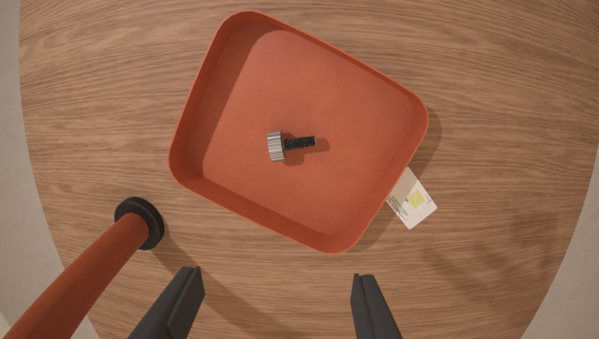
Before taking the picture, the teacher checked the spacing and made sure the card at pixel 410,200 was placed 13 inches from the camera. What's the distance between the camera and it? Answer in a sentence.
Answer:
The depth of the card at pixel 410,200 is 13 inches.
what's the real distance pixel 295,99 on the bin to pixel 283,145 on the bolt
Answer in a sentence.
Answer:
The Euclidean distance from pixel 295,99 on the bin to pixel 283,145 on the bolt measures 2 inches.
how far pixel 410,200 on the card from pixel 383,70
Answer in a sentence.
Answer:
The distance from pixel 410,200 on the card to pixel 383,70 is 6.1 inches.
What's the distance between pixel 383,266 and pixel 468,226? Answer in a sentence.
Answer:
Measured point to point, pixel 383,266 and pixel 468,226 are 5.1 inches apart.
